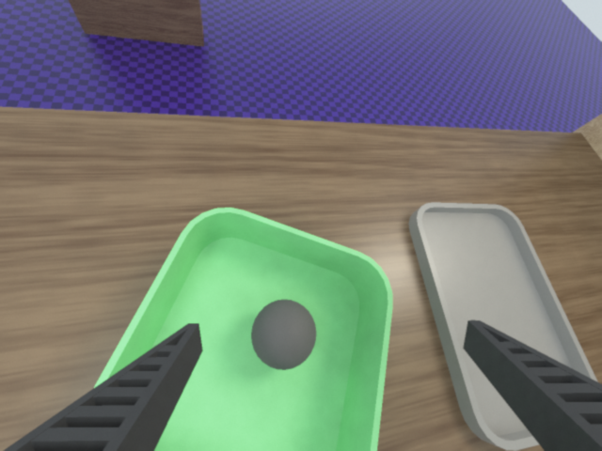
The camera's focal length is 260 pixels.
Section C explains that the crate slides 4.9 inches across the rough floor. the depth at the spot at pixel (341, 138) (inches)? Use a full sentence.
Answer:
The camera is separated from the spot at pixel (341, 138) by 15 inches.
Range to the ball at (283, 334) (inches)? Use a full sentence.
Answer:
Seen from the camera, the ball at (283, 334) lies at a depth of 7.8 inches.
